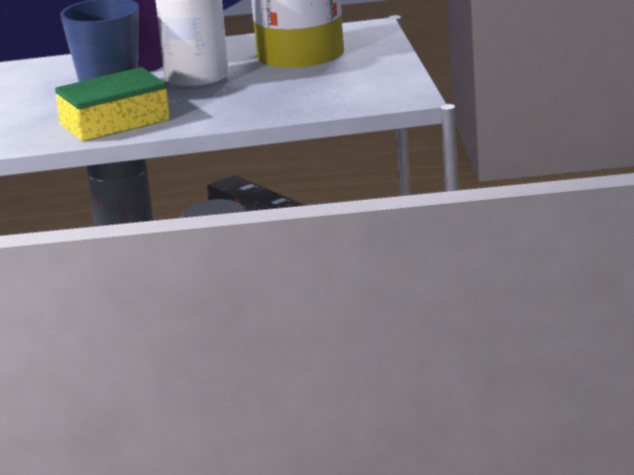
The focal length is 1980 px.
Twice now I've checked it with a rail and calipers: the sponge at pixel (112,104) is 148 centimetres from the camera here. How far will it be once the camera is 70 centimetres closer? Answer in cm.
78 centimetres.
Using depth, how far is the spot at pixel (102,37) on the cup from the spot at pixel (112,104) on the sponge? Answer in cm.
7 centimetres.
